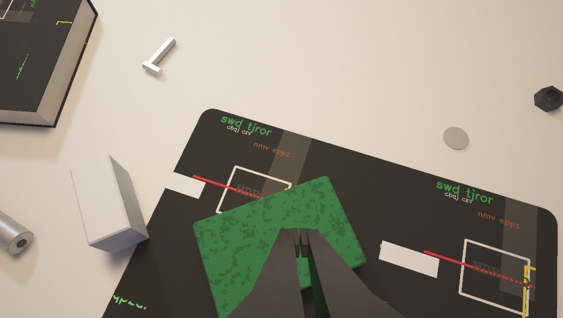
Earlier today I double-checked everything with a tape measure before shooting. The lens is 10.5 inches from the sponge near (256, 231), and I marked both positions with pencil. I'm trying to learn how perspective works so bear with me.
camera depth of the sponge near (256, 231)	10.5 inches
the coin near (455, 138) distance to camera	13.4 inches
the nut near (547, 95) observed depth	14.3 inches
